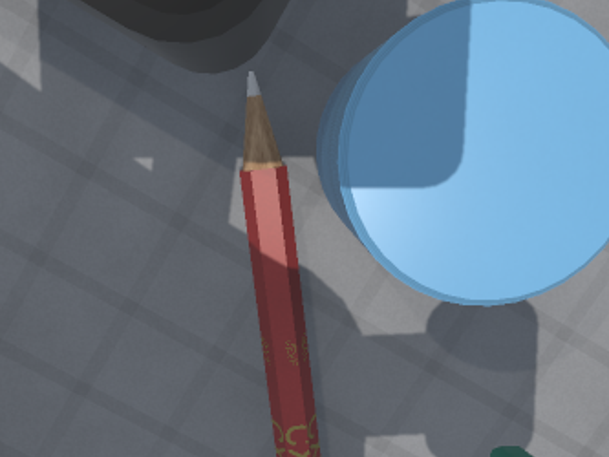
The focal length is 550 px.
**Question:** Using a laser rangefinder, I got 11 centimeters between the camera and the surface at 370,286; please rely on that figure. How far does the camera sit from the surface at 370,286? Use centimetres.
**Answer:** 11 centimetres

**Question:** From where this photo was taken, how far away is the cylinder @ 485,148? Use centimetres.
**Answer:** 7.3 centimetres

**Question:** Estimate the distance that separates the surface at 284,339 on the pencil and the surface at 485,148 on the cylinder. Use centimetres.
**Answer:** 5.1 centimetres

